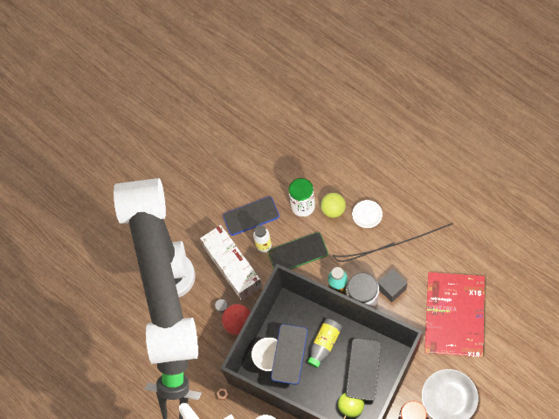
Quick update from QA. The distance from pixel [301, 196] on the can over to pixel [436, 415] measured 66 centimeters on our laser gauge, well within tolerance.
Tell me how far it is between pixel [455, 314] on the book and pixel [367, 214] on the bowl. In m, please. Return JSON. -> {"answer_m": 0.37}
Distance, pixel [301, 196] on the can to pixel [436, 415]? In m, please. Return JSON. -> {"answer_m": 0.66}
